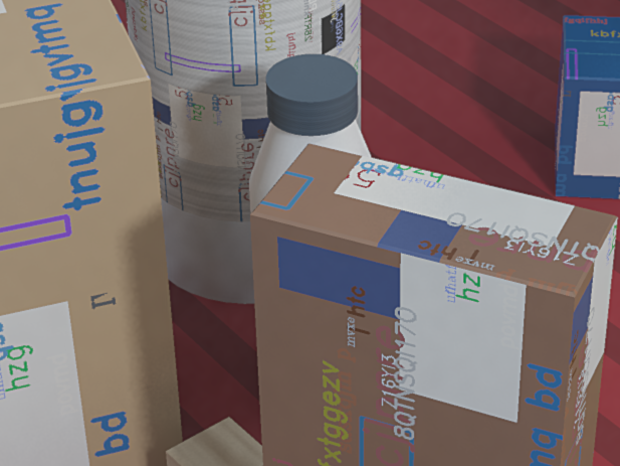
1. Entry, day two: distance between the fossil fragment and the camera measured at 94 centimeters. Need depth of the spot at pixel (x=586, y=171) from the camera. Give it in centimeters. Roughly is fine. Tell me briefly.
About 74 centimeters from the camera.
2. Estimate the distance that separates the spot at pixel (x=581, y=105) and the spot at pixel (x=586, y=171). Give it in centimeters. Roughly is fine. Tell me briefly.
About 3 centimeters, straight-line.
